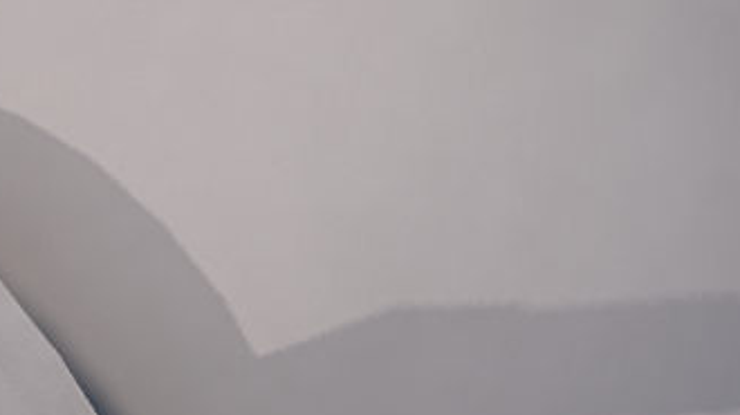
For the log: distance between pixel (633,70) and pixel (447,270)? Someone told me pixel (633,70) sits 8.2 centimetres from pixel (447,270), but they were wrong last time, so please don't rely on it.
~8.1 centimetres

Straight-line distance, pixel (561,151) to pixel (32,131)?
~13.4 centimetres

